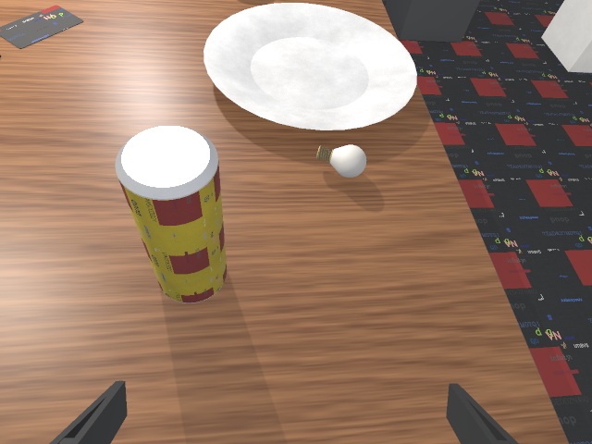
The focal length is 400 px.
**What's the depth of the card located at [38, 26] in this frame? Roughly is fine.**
0.49 m.

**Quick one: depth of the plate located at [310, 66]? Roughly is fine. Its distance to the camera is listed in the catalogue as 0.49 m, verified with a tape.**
0.49 m.

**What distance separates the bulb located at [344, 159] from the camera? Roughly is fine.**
0.37 m.

